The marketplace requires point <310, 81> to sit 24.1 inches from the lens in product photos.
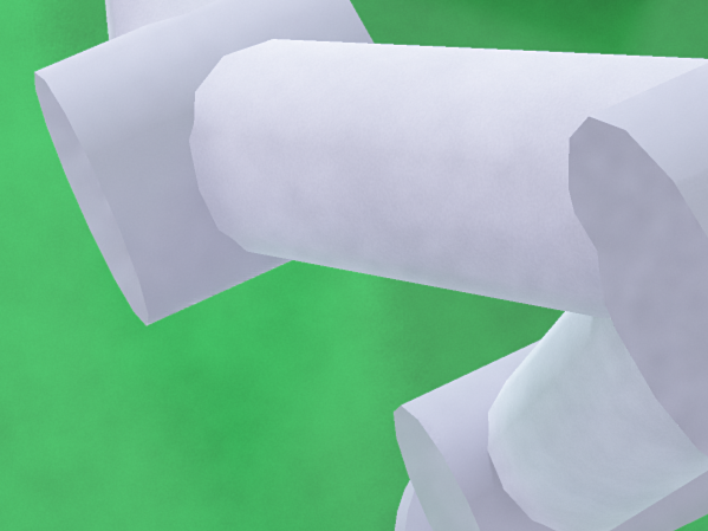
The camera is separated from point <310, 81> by 22.9 inches.
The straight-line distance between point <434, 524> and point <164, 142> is 9.3 inches.
